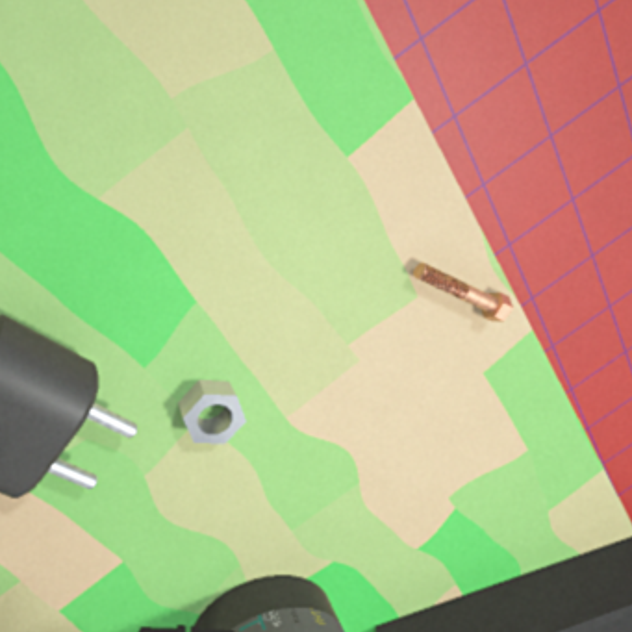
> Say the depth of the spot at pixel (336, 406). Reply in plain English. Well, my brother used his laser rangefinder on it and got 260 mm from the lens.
260 mm from the camera.
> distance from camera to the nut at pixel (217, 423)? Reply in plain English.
238 mm from the camera.
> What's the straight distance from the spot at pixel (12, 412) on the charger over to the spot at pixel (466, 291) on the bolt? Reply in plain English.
It comes to 161 mm.
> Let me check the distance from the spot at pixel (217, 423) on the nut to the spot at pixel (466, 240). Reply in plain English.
I get 112 mm.
